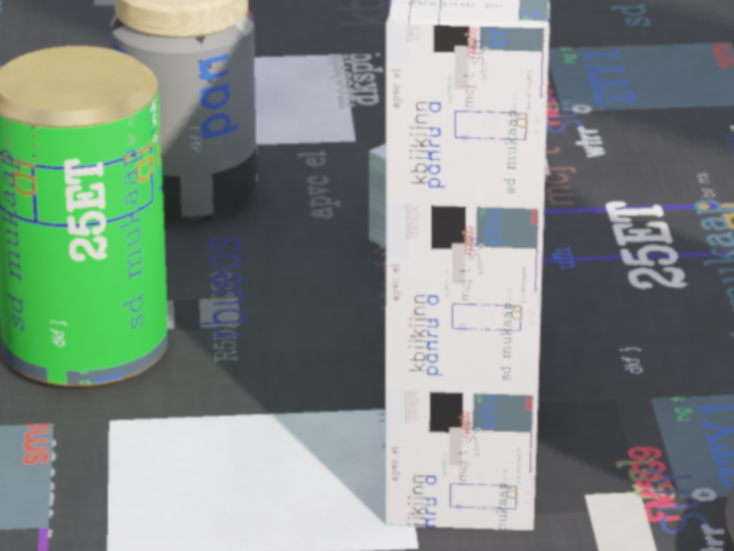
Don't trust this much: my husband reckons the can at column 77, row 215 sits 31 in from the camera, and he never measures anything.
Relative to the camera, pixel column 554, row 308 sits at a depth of 46 in.
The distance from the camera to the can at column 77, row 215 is 43 in.
